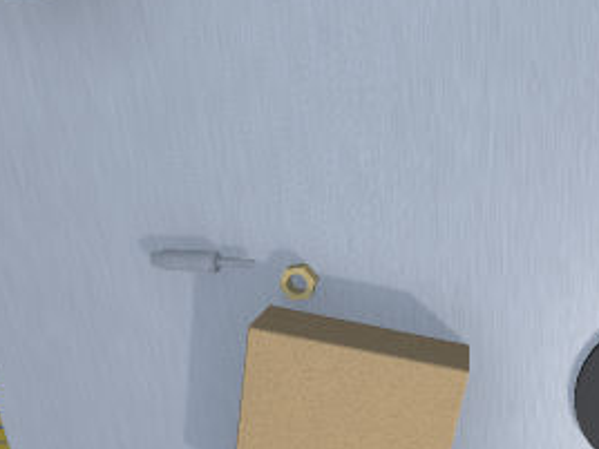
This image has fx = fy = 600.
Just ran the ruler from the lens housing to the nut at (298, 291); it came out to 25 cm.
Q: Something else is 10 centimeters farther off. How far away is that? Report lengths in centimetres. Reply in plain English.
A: It works out to 35 centimeters.
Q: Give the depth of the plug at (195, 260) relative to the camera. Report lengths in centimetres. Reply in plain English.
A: The camera is 25.3 centimeters from the plug at (195, 260).
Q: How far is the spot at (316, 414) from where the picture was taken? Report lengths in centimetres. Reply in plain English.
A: Depth: 23.2 centimeters.
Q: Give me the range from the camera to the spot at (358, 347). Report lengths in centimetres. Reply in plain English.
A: 22.4 centimeters.
